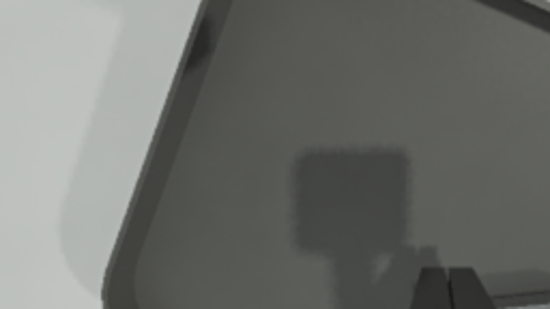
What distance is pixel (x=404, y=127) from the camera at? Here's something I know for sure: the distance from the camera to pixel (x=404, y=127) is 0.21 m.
0.21 m
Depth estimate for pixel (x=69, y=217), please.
0.28 m
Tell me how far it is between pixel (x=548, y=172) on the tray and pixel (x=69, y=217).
0.2 m
